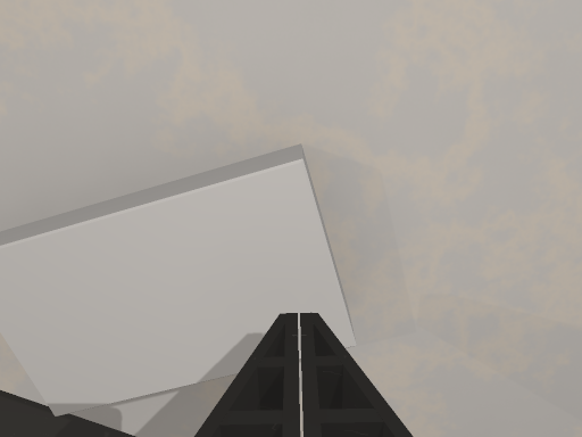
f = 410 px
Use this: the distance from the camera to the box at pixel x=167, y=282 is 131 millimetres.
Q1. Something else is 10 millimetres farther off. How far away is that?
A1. 141 millimetres

